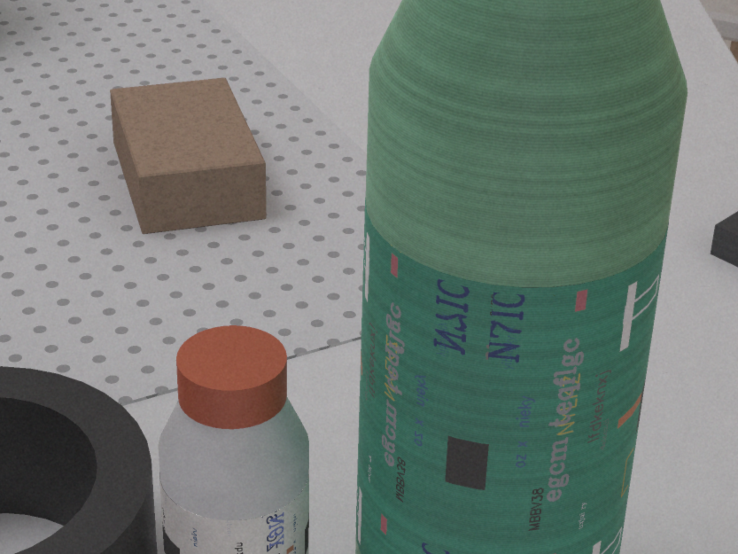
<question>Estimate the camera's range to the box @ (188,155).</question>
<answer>approximately 668 millimeters</answer>
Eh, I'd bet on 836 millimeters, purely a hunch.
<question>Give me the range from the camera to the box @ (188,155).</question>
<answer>approximately 668 millimeters</answer>
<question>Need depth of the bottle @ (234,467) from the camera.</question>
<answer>approximately 432 millimeters</answer>
